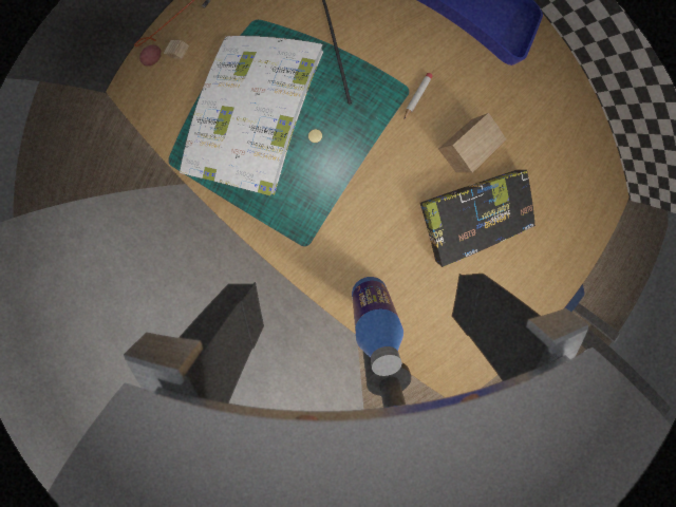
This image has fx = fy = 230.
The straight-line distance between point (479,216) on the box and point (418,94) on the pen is 0.193 m.
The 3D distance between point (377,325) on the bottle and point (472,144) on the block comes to 0.255 m.
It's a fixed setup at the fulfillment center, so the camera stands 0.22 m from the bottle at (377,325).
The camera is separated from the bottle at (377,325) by 0.22 m.
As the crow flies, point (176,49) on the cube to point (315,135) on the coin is 0.279 m.
